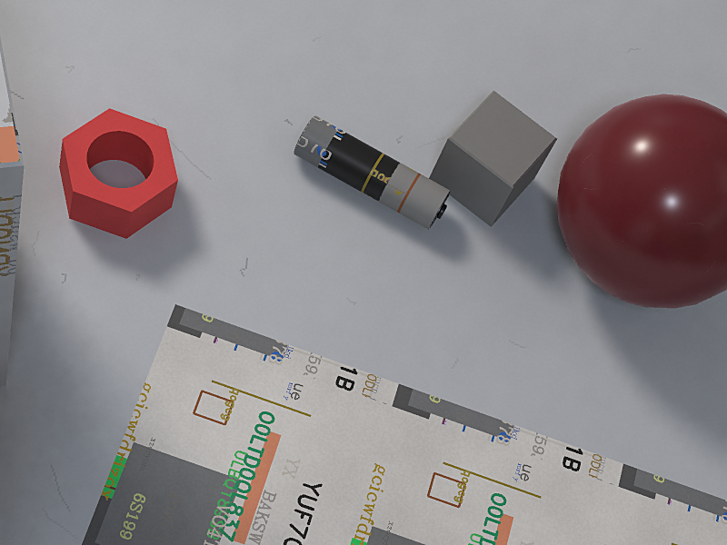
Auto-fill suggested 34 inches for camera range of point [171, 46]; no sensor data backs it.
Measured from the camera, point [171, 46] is 22.4 inches away.
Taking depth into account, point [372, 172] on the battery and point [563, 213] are 2.4 inches apart.
